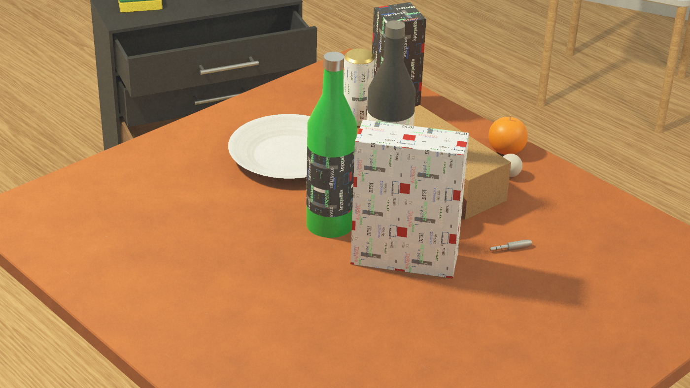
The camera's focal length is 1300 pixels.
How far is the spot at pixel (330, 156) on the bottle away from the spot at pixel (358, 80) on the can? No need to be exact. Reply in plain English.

About 34 cm apart.

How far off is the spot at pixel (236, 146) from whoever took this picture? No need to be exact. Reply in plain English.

222 cm.

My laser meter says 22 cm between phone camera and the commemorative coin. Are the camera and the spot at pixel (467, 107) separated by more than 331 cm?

Yes.

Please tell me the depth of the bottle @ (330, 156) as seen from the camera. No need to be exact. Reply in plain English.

It's roughly 196 cm from the lens.

